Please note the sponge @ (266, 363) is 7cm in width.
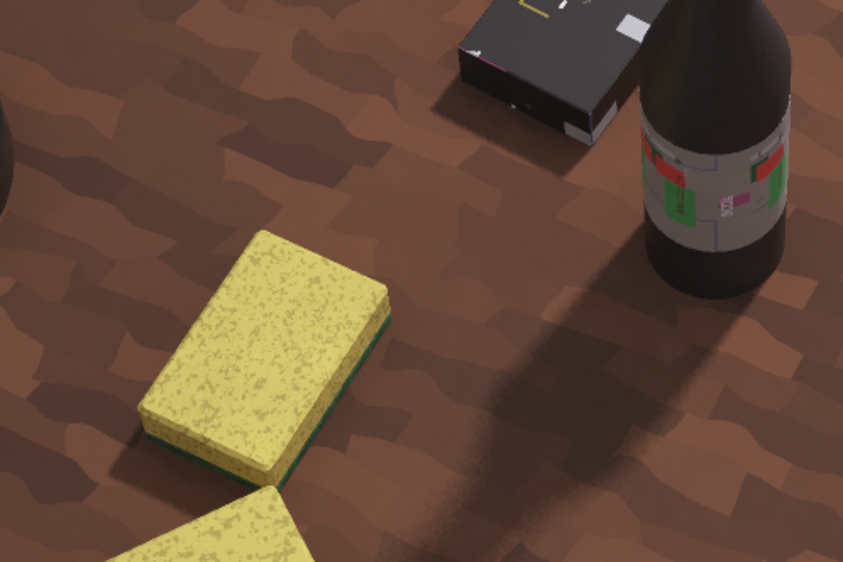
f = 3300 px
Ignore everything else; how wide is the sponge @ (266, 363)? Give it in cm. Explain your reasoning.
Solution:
Physical span ≈ 7.0 cm, as given
No estimate is needed, so the answer is 7.0 cm.
